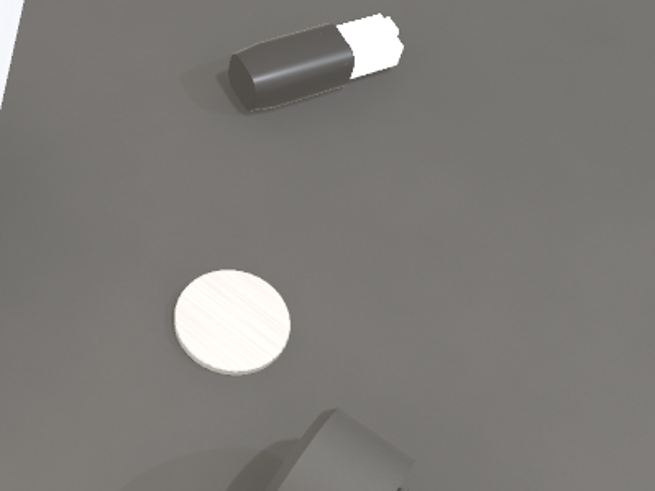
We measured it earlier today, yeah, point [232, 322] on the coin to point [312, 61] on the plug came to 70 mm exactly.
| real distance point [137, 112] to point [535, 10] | 117 mm |
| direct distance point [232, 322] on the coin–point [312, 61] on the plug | 70 mm |
